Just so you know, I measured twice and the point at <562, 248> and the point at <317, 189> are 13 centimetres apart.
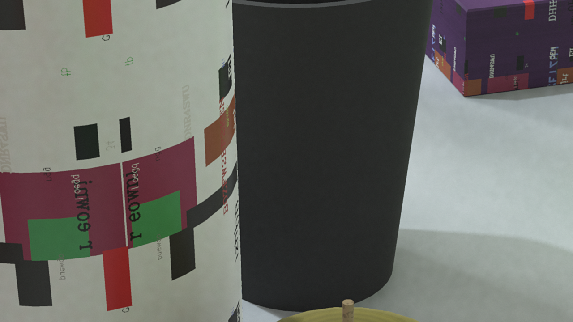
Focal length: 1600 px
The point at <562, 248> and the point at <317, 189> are 13 centimetres apart.
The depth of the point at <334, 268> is 62.3 centimetres.
